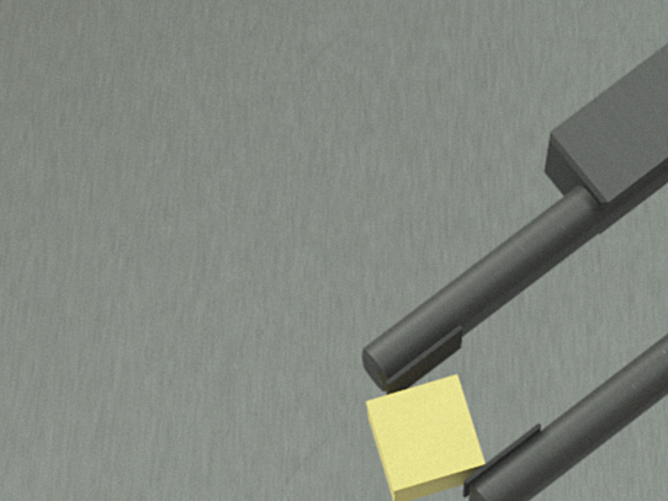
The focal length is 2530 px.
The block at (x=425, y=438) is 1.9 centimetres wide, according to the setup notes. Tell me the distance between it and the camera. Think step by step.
Real size ≈ 1.9 cm, as given
Edges: (380, 453), (472, 425)
Size in the image = √((472 − 380)² + (453 − 425)²) = 96 px
Distance = focal length × real size / size in the image = 2530 × 1.9 / 96 = 50.1 cm
